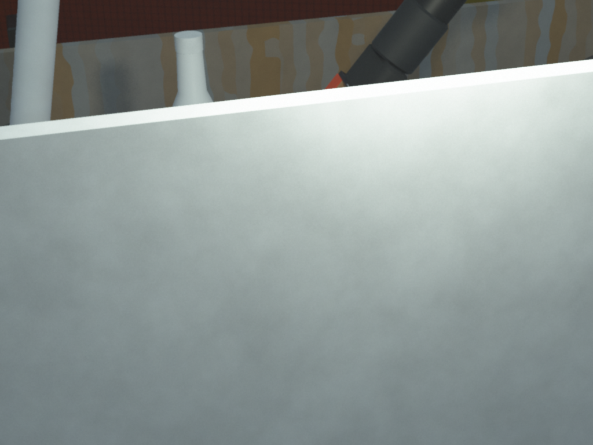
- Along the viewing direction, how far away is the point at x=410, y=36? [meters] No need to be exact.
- Estimated at 1.19 meters.
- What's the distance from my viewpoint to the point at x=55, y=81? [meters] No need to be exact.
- Close to 1.61 meters.
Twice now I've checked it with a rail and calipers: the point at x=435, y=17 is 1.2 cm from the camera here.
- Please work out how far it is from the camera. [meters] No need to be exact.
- About 1.18 meters, going by the photo. Is 1.2 cm a typo?
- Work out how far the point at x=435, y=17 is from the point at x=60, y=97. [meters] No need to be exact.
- ~0.68 meters
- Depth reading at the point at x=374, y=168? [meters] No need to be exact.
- 0.62 meters or so.
